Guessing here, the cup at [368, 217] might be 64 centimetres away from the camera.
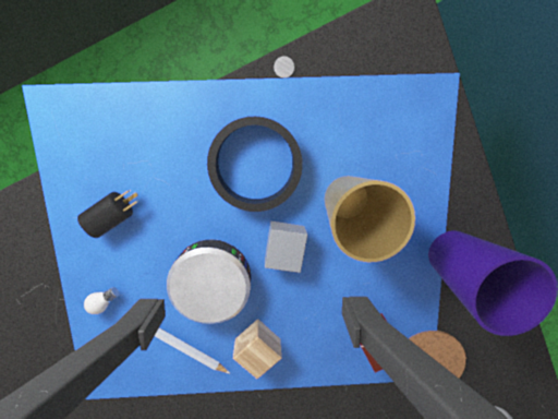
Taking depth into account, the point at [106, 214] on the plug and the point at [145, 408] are 25.6 centimetres apart.
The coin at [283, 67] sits 33.8 centimetres from the camera.
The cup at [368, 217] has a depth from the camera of 35.4 centimetres.
